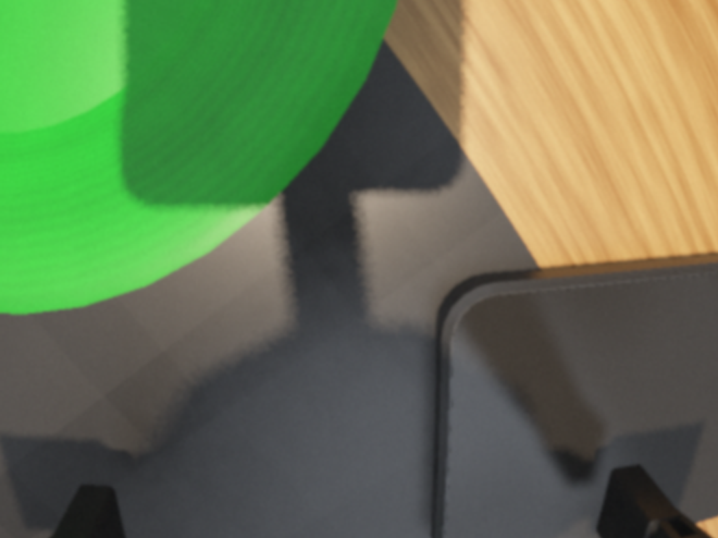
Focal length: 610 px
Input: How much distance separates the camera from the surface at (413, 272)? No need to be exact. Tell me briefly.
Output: Depth: 5in.
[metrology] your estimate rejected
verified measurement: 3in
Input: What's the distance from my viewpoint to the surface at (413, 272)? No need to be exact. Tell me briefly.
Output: Using the given value, 3in.
